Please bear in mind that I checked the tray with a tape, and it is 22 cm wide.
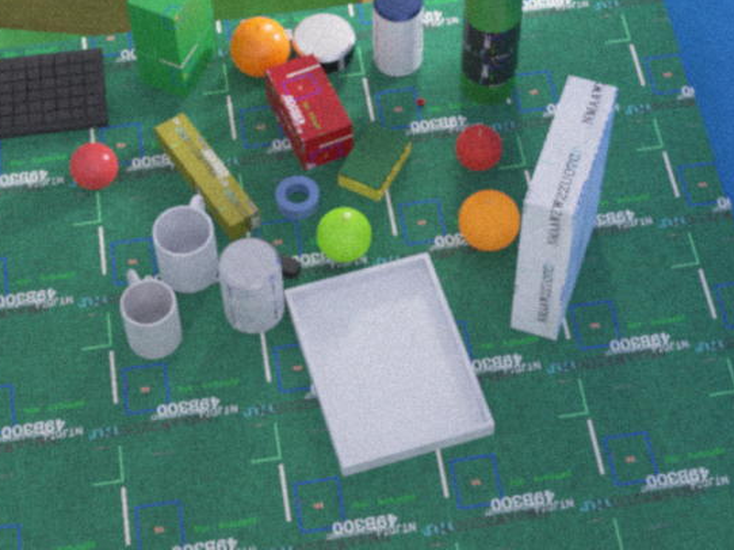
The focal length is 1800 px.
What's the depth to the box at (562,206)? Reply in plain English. The box at (562,206) sits 233 cm from the camera.
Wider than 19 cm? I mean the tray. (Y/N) Y
